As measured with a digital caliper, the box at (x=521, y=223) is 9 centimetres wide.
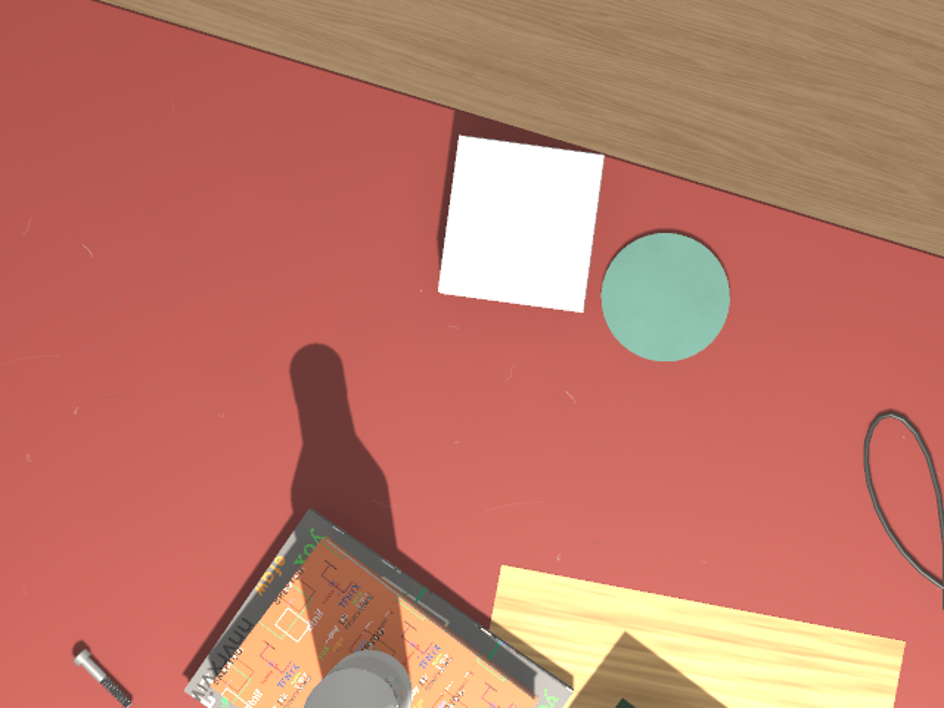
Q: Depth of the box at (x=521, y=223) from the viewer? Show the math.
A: Real size ≈ 9.0 cm (given)
Opposite edges: (449, 214), (594, 233)
Size in pixels = √((594 - 449)² + (233 - 214)²) = 146 px
Focal length ≈ 2570 px
Distance from the camera = focal length × real size / size in pixels = 2570 × 9.0 / 146 = 158.4 cm
